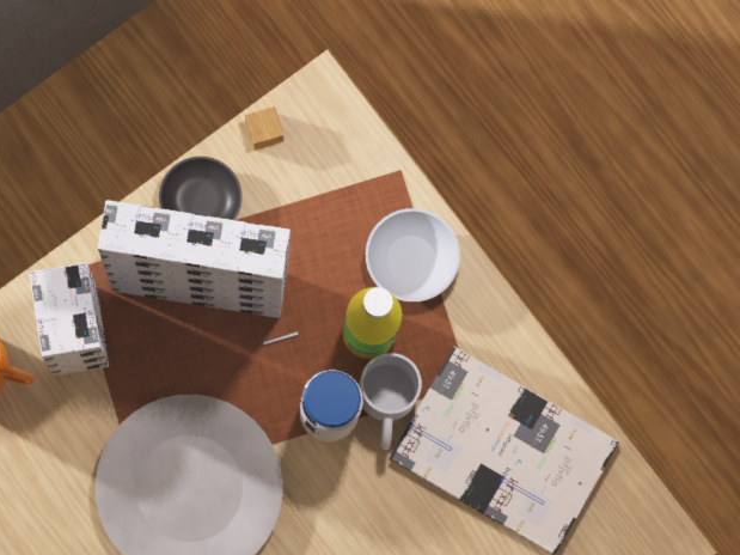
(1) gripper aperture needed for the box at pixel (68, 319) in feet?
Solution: 0.2
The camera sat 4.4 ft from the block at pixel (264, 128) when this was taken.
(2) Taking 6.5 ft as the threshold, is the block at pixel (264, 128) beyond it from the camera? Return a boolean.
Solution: False
